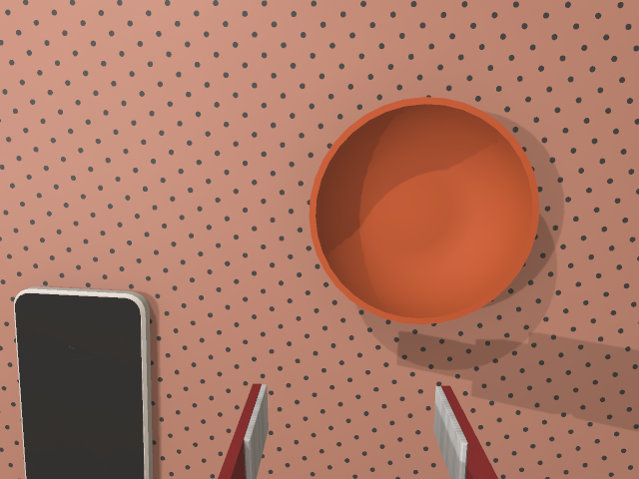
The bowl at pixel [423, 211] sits 0.213 m from the camera.
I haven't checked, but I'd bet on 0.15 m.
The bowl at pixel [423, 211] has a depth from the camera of 0.213 m.
